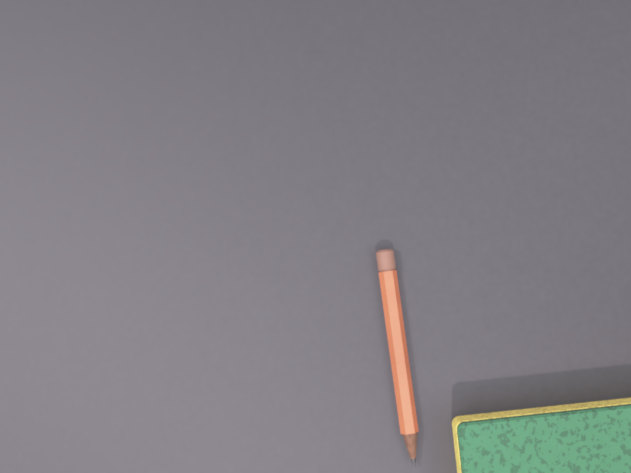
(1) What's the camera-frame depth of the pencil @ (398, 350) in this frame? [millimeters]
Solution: 427 mm
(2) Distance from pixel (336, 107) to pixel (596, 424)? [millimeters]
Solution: 183 mm
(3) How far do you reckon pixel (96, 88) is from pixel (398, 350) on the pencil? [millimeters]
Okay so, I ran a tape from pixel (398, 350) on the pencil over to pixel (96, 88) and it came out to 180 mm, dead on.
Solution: 180 mm
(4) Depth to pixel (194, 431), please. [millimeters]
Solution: 424 mm
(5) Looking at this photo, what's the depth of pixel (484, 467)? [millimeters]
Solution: 397 mm
